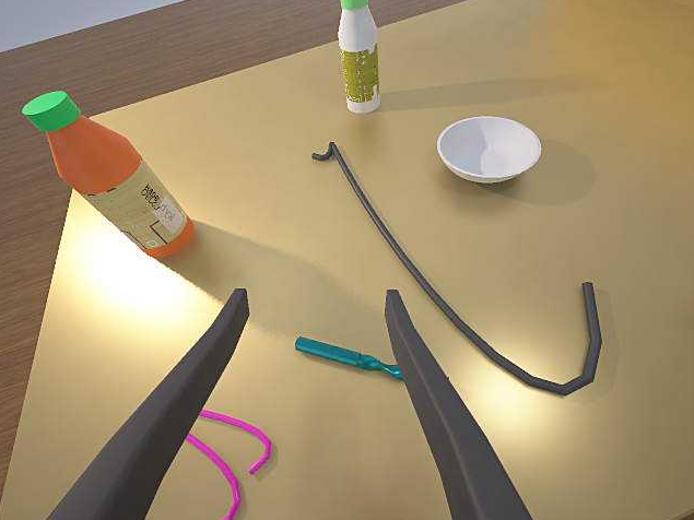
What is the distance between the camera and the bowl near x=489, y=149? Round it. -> Approximately 36 centimeters
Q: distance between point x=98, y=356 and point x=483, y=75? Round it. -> Approximately 55 centimeters
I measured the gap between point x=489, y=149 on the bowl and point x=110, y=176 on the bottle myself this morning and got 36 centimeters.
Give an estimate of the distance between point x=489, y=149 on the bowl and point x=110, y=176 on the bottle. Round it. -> 36 centimeters
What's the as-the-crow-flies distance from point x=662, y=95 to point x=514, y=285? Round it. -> Approximately 33 centimeters
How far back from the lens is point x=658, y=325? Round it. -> Approximately 23 centimeters
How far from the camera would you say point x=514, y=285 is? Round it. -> Approximately 26 centimeters
